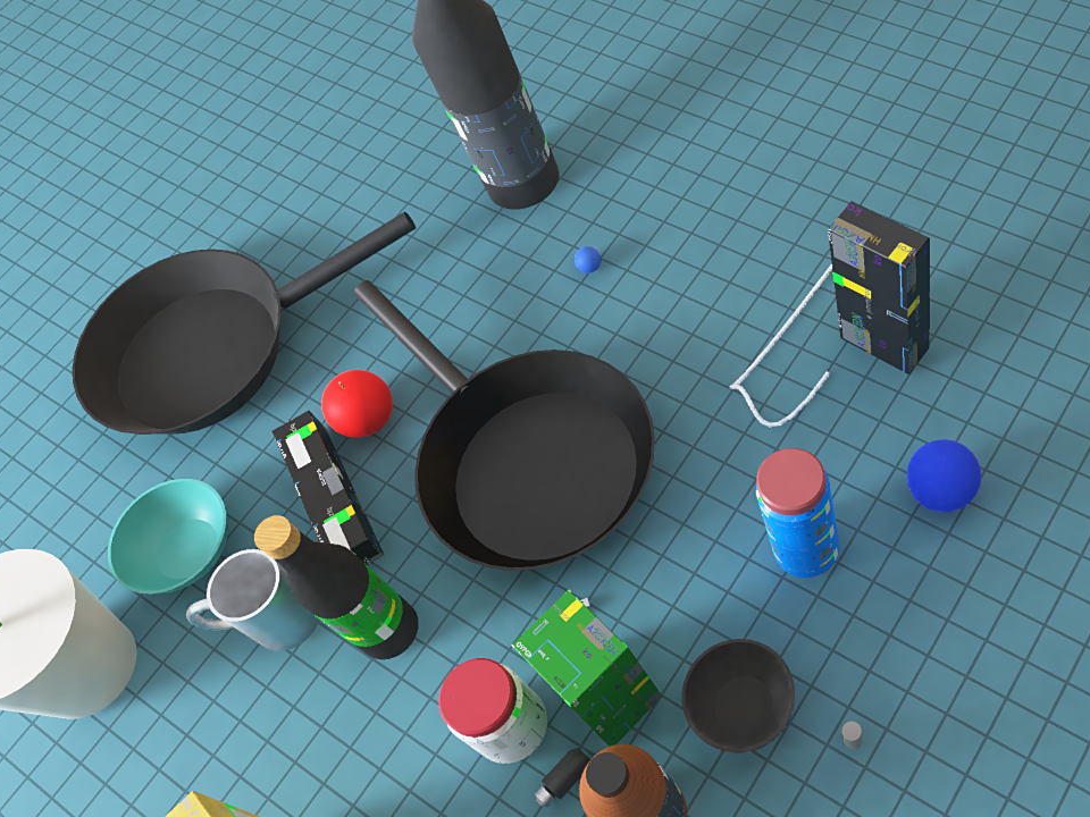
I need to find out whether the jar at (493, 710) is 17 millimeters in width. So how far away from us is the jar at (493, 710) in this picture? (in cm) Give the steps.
Physical size ≈ 6.7 cm
Edge pixels: (463, 740), (523, 681)
Size in pixels = √((523 - 463)² + (740 - 681)²) = 84 px
Focal length ≈ 1170 px
Depth = focal length · physical size / size in pixels = 1170 · 6.7 / 84 = 93.3 cm
